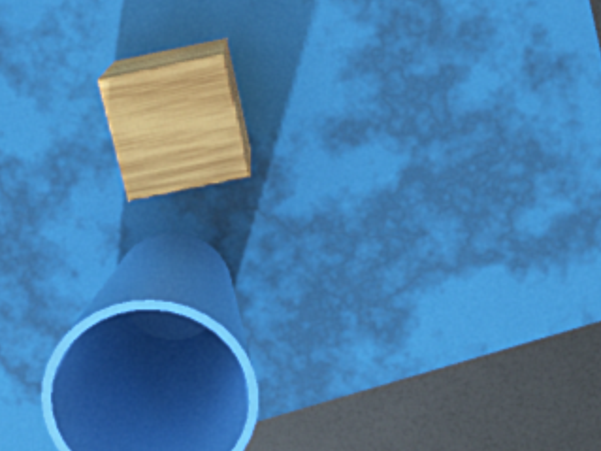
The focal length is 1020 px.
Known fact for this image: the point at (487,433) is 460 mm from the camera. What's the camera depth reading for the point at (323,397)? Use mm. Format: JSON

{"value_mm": 450}

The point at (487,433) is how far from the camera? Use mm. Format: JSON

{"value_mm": 460}

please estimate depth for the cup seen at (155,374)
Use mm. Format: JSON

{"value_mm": 408}

